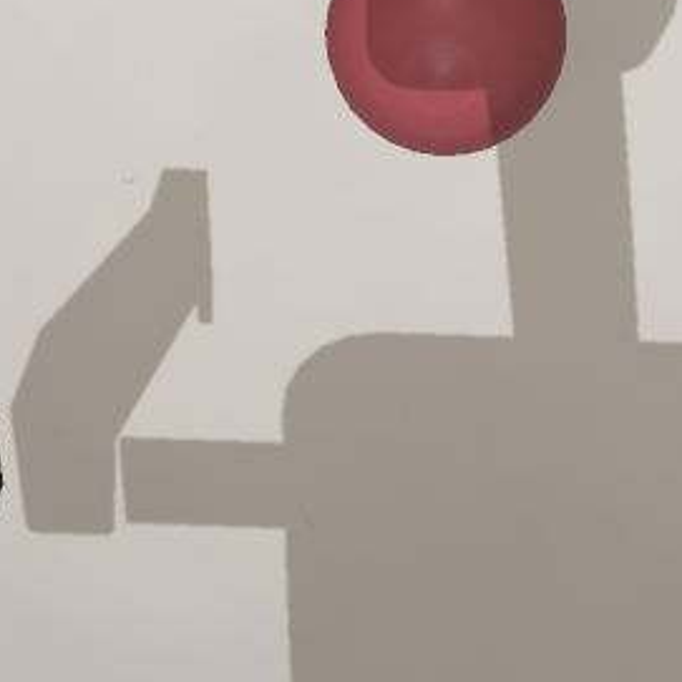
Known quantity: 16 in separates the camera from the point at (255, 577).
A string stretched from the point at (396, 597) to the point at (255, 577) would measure 1.6 in.
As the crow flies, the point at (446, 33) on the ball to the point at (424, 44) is 0.2 in.
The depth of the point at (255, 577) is 16 in.
